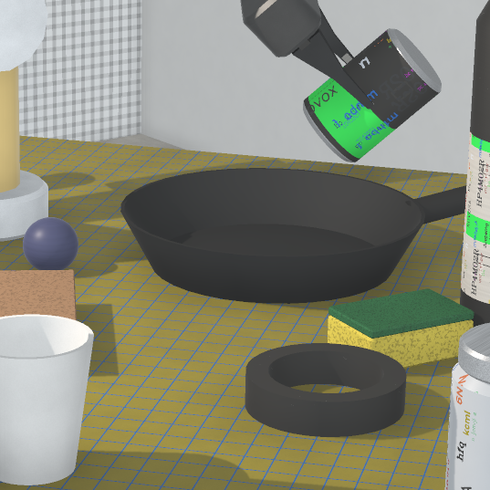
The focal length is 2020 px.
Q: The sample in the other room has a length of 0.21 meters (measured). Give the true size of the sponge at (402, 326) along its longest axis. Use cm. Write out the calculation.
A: Distance from the camera: about 141.2 cm
Edge pixels: (333, 343), (472, 318)
Size in the image = sqrt((472 - 333)^2 + (343 - 318)^2) = 141 px
Physical size = distance from the camera * size in the image / focal length = 141.2 * 141 / 2020 = 9.9 cm
